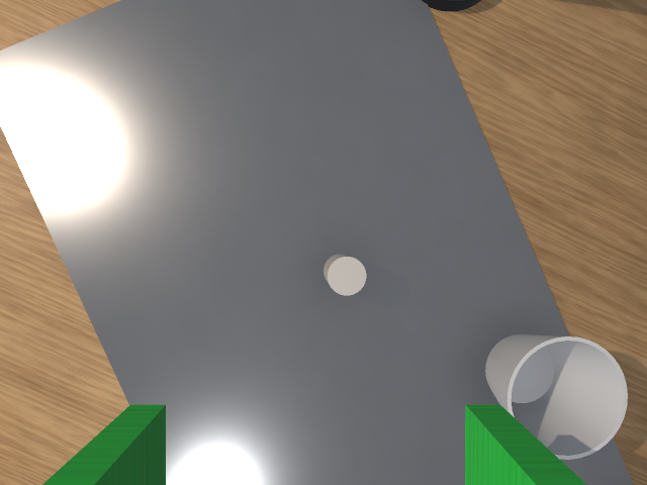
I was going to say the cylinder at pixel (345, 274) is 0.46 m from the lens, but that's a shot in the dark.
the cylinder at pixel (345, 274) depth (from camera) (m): 0.38
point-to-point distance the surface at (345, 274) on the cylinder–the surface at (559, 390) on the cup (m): 0.22
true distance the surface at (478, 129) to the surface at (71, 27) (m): 0.36
